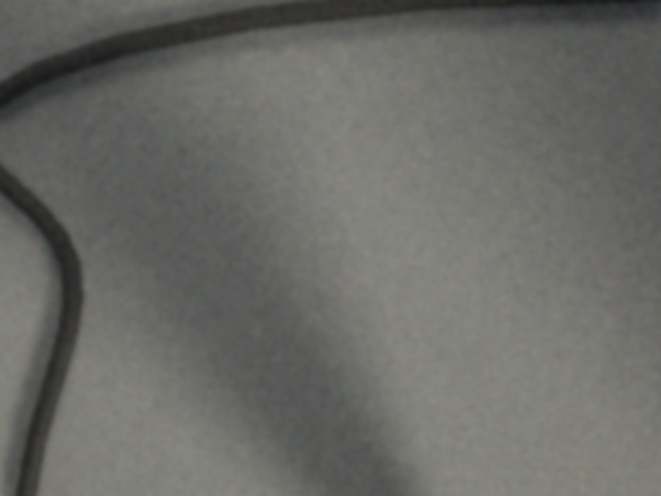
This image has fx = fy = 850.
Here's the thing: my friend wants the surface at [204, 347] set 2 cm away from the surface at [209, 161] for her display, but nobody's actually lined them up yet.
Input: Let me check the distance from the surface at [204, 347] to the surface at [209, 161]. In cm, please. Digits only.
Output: 2.7
